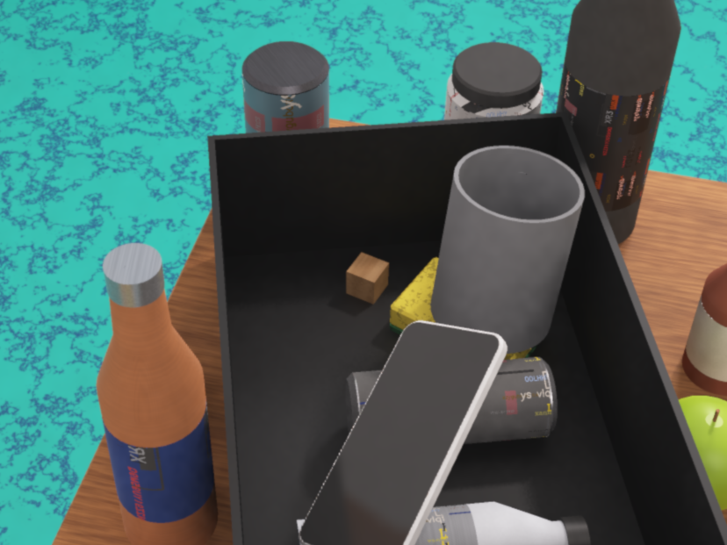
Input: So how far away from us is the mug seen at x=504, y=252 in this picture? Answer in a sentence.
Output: I'd estimate 808 mm.
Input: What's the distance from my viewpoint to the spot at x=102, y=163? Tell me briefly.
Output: Maybe 2349 mm.
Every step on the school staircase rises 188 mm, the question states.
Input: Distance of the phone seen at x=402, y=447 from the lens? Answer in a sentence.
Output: That's 725 mm.
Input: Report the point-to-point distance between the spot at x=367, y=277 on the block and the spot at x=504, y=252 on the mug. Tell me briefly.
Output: About 148 mm, straight-line.
